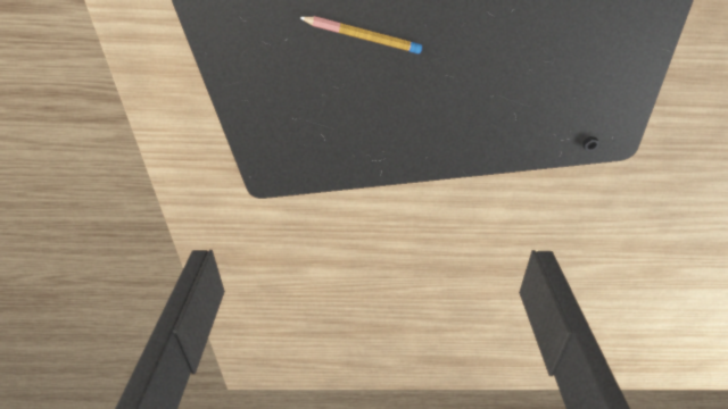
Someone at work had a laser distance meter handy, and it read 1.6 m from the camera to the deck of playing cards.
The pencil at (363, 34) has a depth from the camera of 0.35 m.
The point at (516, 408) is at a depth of 2.46 m.
